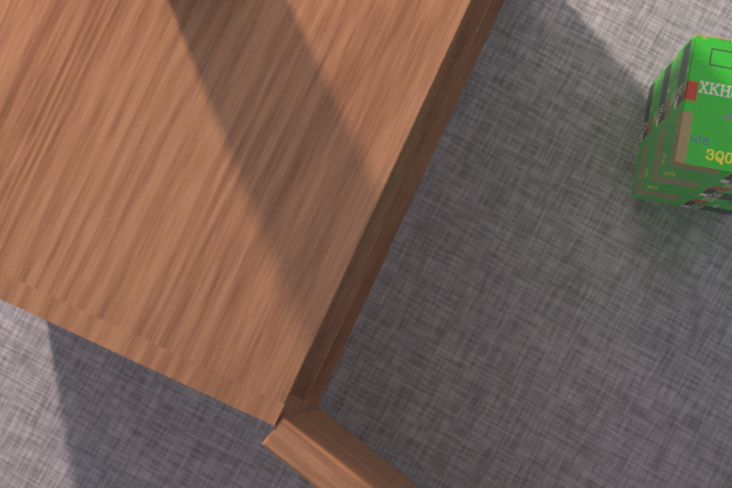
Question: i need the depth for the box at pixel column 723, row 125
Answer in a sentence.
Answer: Measured from the camera, the box at pixel column 723, row 125 is 1140 mm away.

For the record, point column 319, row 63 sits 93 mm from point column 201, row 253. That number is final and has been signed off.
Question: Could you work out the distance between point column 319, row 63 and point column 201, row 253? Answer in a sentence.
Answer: A string stretched from point column 319, row 63 to point column 201, row 253 would measure 93 mm.

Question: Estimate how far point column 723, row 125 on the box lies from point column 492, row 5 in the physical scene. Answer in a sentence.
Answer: From point column 723, row 125 on the box to point column 492, row 5 it is 245 mm.

